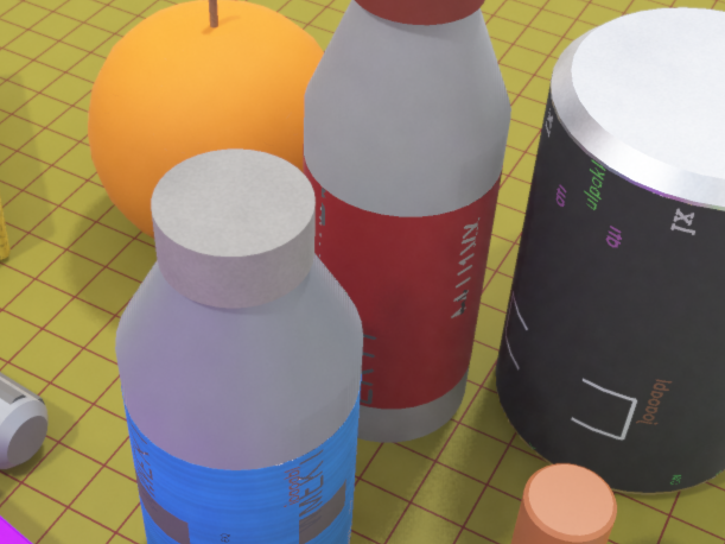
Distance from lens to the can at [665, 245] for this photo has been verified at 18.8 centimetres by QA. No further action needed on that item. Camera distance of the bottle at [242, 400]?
16.4 centimetres
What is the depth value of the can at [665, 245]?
18.8 centimetres
